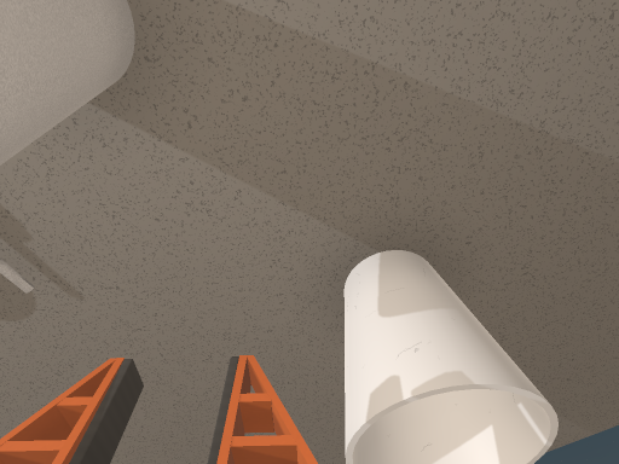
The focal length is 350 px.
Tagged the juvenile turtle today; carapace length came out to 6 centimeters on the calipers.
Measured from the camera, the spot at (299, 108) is 17 centimeters away.
